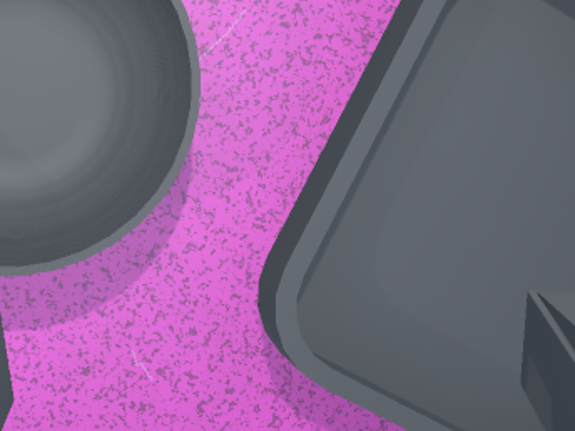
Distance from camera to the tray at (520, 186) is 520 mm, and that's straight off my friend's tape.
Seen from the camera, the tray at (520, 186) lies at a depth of 520 mm.
